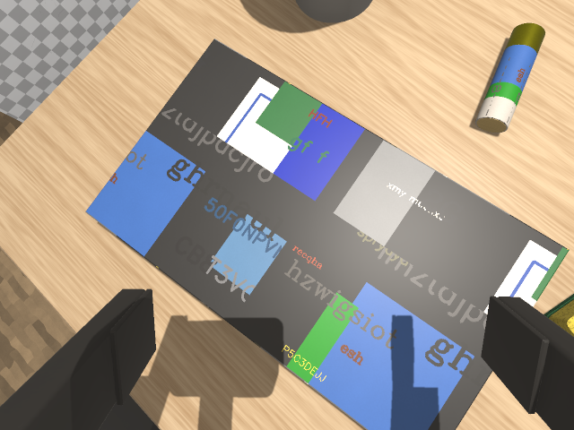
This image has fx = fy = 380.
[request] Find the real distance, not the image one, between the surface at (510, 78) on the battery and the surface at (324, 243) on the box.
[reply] 5.8 inches
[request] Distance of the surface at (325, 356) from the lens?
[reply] 7.7 inches
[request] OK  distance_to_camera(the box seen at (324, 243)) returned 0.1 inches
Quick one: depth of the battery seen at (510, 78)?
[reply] 8.7 inches
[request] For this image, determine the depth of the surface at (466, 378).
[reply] 7.4 inches
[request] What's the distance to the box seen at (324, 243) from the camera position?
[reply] About 8.1 inches, going by the photo. Is 0.1 inches a typo?
